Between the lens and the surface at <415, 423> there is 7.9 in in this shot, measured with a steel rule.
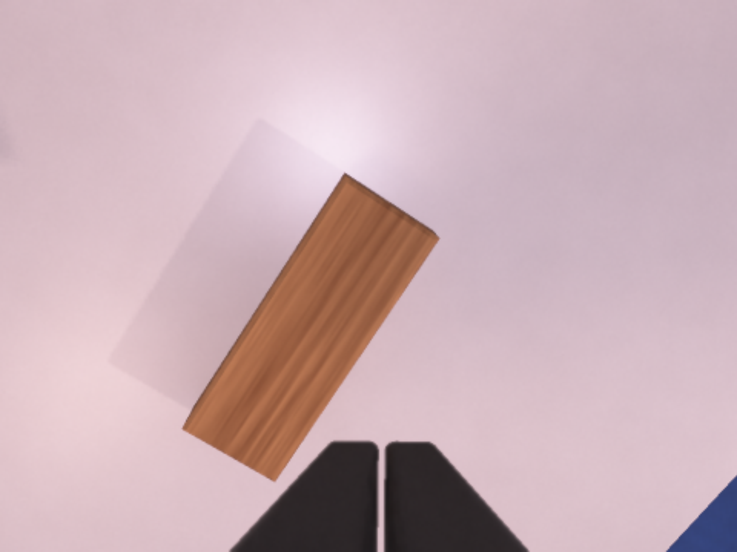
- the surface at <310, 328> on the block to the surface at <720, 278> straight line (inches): 4.5
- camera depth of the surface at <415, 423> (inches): 7.9
